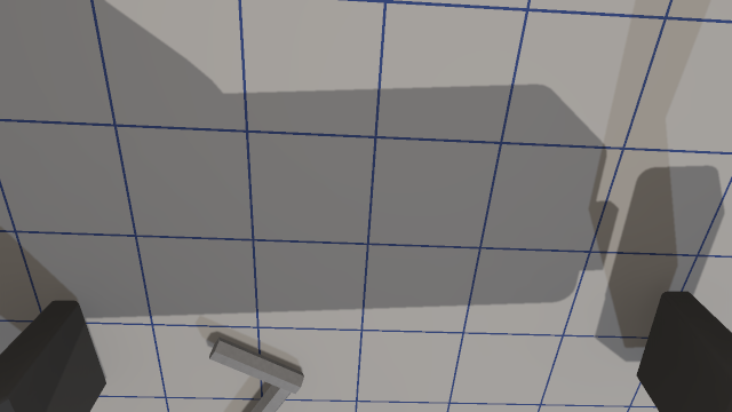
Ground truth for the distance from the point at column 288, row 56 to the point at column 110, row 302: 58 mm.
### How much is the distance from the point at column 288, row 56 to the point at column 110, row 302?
58 mm

